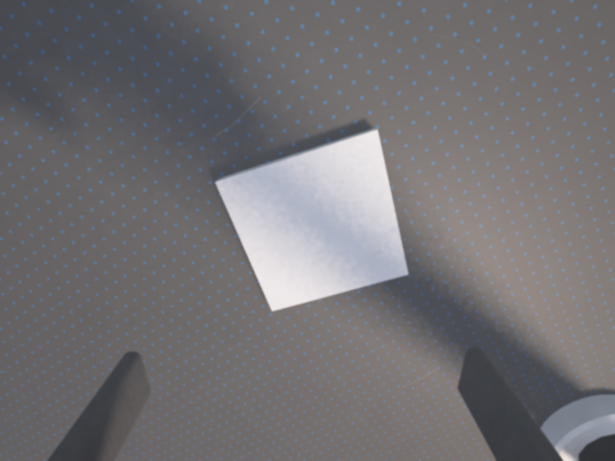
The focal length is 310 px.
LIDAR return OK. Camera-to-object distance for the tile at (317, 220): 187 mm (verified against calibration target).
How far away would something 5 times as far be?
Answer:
935 mm
